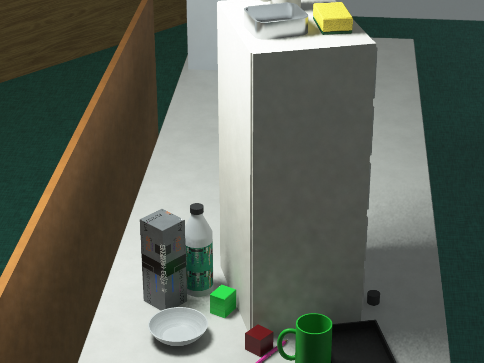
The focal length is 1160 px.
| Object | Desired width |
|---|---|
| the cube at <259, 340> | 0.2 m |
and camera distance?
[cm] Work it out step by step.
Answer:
True size ≈ 6.8 cm
Edge pixels: (244, 333), (273, 347)
Size in pixels = √((273 − 244)² + (347 − 333)²) = 32 px
Depth = focal length × true size / size in pixels = 1160 × 6.8 / 32 = 246.5 cm
